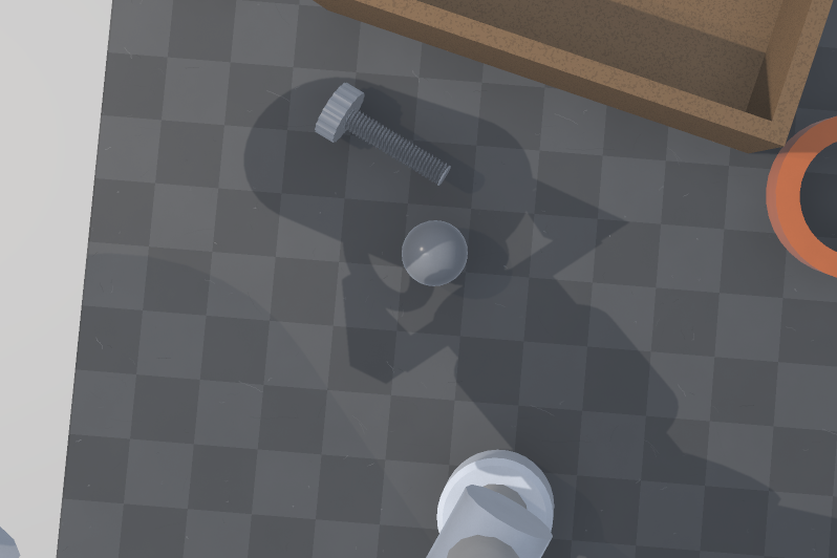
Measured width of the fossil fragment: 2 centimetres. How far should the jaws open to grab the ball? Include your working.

Depth ≈ 87.0 cm
Edges: (411, 276), (457, 230)
Size in pixels = √((457 − 411)² + (276 − 230)²) = 65 px
Focal length ≈ 1350 px
Actual size = depth × size in pixels / focal length = 87.0 × 65 / 1350 = 4.2 cm
